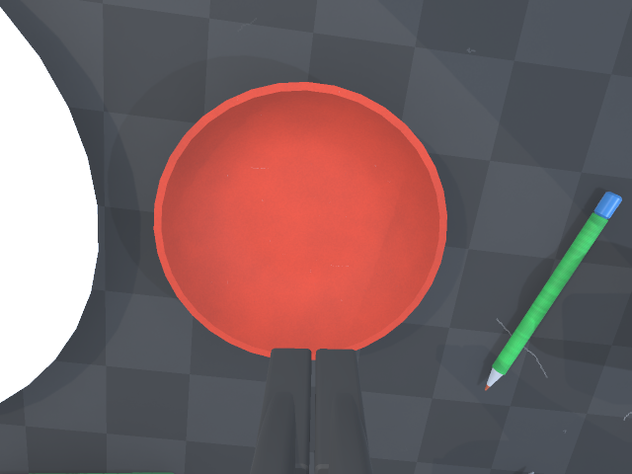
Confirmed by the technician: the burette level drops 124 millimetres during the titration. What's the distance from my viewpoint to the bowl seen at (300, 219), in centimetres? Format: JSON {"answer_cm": 22.7}
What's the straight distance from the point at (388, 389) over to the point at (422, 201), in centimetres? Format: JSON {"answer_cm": 10.8}
